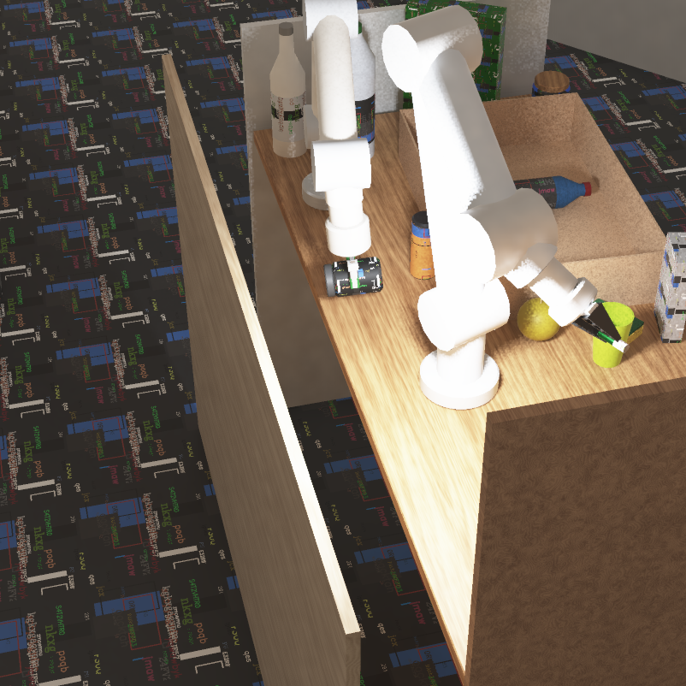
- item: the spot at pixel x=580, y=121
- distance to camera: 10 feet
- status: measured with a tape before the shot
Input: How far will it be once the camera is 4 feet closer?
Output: That would be 6 feet.
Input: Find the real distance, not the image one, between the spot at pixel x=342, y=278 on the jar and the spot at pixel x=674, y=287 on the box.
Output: 2 feet
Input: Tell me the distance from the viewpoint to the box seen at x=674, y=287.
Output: 8.2 feet.
